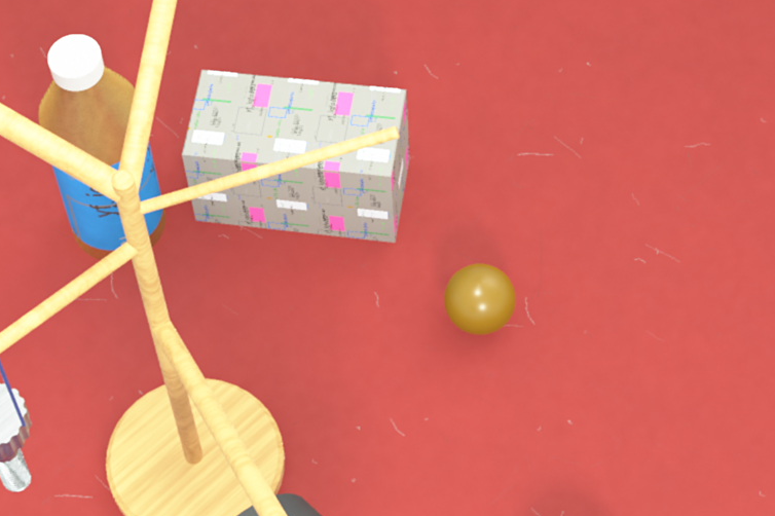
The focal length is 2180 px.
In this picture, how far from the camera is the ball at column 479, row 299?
1.29m.
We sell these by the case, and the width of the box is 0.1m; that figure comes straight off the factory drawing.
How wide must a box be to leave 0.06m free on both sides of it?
0.22m.
